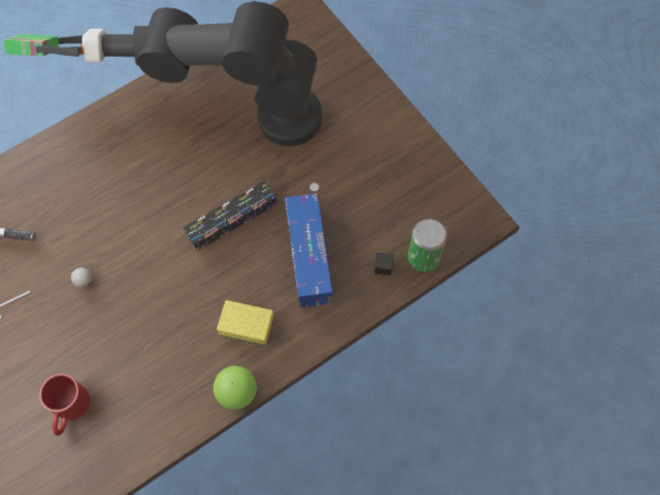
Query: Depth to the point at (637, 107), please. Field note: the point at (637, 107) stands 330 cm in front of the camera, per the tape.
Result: That's given as 330 cm.
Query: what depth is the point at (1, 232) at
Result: The depth is 207 cm.
